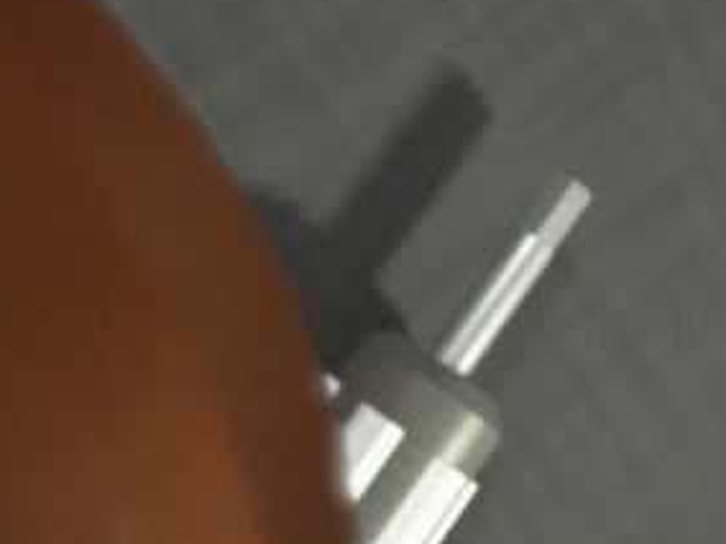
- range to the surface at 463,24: 16.4 centimeters
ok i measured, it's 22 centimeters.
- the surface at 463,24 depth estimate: 22 centimeters
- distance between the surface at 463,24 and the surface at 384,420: 7.9 centimeters
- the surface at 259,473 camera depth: 4.8 centimeters
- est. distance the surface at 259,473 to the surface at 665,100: 20.3 centimeters
